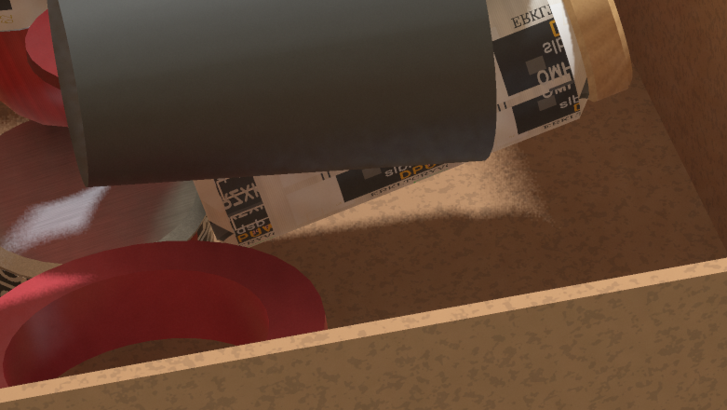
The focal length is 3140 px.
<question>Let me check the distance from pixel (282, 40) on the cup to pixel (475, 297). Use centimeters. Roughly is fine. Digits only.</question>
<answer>23</answer>
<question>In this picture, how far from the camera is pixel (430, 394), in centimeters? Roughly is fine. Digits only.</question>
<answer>74</answer>
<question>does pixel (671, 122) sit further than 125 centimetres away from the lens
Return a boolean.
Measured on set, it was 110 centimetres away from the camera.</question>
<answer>false</answer>
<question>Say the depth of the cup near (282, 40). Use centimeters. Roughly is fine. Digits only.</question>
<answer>84</answer>
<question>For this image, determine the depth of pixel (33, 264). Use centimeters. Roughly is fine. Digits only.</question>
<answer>101</answer>
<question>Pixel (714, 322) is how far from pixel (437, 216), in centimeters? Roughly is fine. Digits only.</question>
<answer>34</answer>
